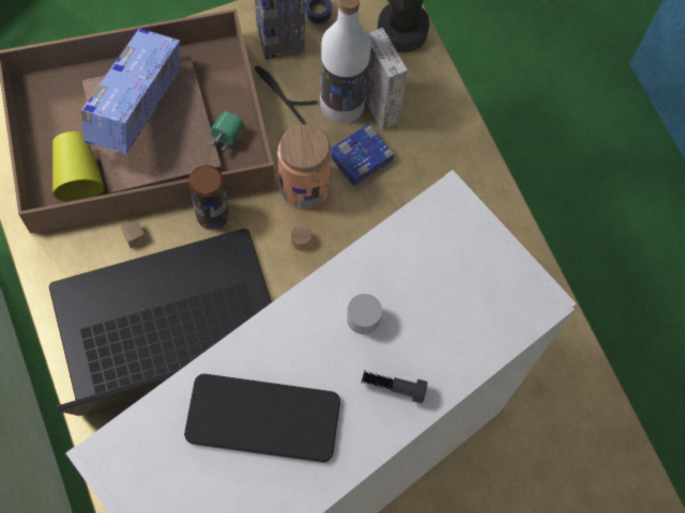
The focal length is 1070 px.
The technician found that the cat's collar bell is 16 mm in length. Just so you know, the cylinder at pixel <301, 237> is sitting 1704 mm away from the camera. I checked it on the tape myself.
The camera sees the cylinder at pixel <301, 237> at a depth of 1704 mm.
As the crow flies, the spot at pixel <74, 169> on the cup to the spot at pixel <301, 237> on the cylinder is 370 mm.
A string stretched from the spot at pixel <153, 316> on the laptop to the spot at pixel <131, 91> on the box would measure 352 mm.
